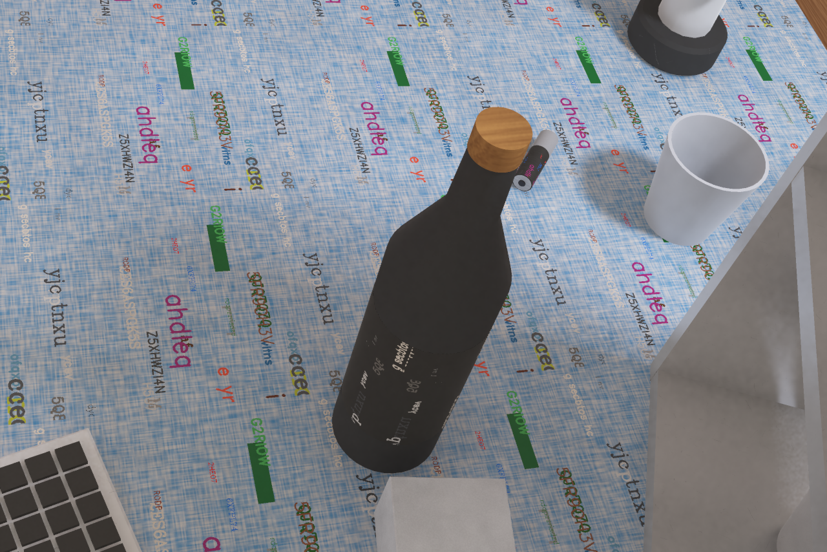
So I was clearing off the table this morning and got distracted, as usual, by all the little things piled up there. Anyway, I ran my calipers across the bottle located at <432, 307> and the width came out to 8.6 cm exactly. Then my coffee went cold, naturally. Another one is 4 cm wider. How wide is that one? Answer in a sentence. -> It works out to 12.6 cm.
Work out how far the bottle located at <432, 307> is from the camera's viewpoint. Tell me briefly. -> Depth: 76.1 cm.
